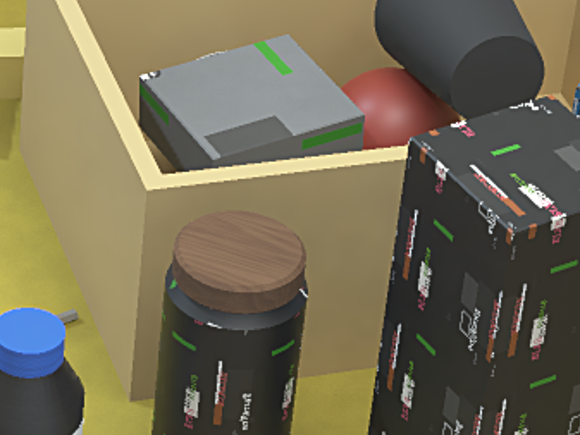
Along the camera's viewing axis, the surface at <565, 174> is 1.25 m out.
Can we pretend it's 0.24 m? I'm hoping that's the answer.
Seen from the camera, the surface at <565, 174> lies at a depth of 1.25 m.
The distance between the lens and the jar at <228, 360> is 1.33 m.
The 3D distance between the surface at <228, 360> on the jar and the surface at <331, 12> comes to 0.31 m.
